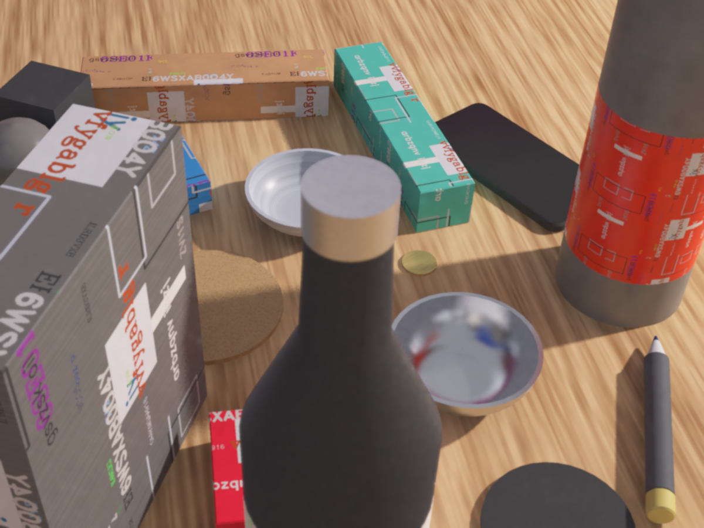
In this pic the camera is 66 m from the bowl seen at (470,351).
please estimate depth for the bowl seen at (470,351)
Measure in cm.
That 66 m doesn't fit this picture. I'd estimate 66 cm.
